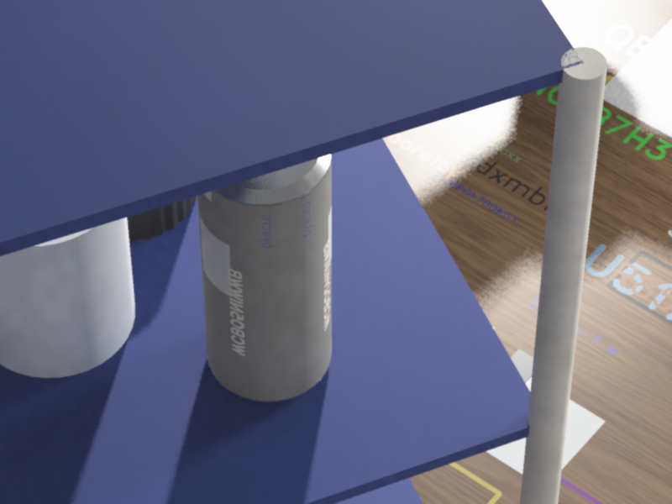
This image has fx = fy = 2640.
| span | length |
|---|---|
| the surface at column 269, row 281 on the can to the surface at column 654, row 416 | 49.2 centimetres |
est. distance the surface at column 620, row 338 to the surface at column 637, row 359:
2.1 centimetres
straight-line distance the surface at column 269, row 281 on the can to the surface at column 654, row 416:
49.2 centimetres
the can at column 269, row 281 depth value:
130.3 centimetres
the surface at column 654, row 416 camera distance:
172.2 centimetres
